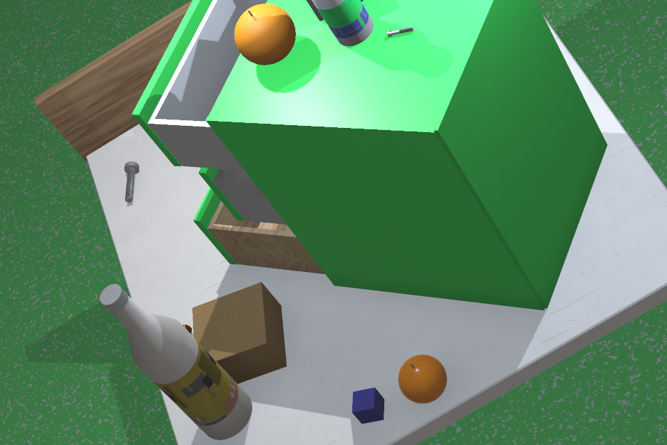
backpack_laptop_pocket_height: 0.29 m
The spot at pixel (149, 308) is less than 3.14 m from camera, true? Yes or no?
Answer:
yes
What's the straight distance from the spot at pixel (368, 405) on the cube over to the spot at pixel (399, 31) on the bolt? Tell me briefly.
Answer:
Close to 0.48 m.
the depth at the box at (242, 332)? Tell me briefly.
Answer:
The camera is 2.14 m from the box at (242, 332).
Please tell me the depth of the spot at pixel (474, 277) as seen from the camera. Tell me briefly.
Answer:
2.02 m or so.
